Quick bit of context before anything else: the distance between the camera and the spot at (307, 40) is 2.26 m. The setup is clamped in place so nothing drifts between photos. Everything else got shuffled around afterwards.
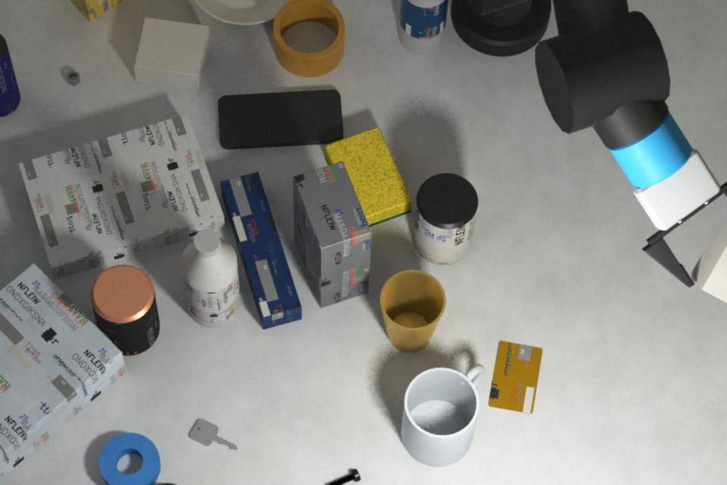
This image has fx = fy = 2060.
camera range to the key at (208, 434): 2.06 m
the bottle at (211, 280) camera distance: 2.01 m
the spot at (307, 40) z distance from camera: 2.26 m
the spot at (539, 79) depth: 1.81 m
